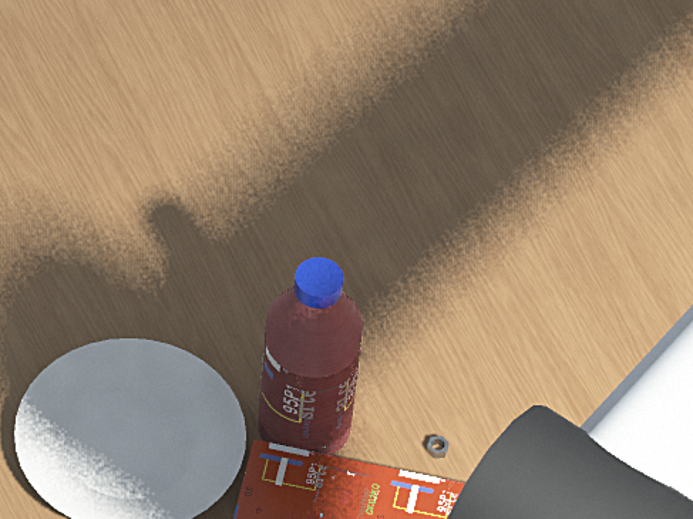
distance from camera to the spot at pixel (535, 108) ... 3.24 m
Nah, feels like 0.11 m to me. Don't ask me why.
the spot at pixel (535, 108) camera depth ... 3.24 m
